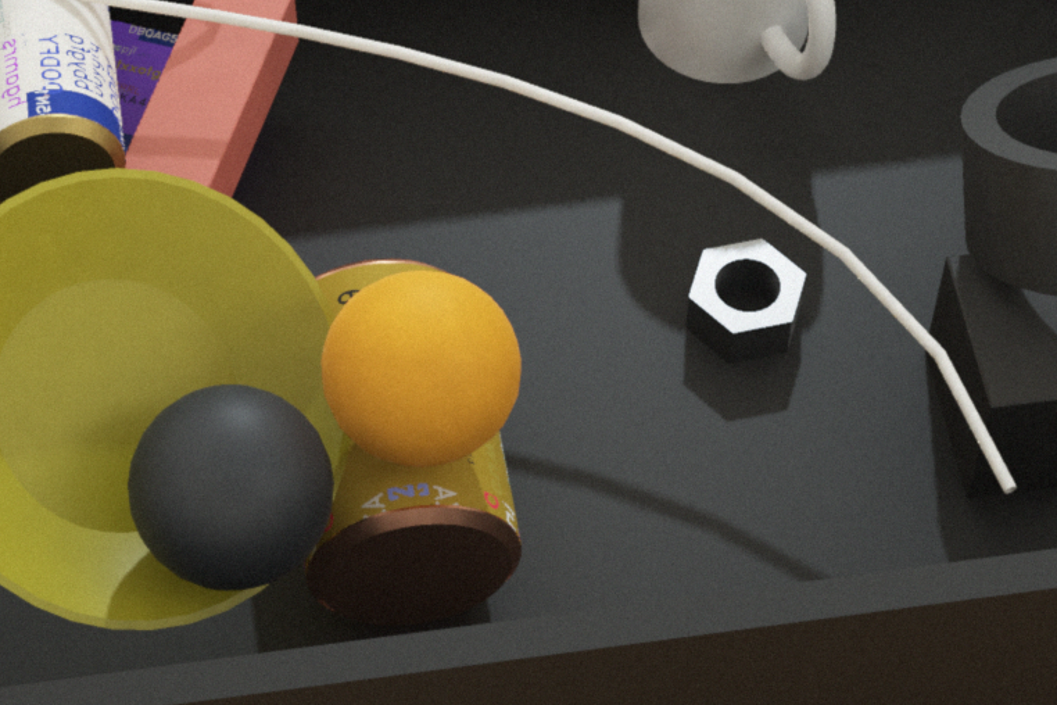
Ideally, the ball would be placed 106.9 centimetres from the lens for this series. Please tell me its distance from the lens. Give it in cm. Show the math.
Actual size ≈ 6.5 cm
Opposite edges: (128, 487), (333, 487)
Size in the image = 333 - 128 = 205 px
Focal length ≈ 2990 px
Distance = focal length · actual size / size in the image = 2990 · 6.5 / 205 = 94.8 cm
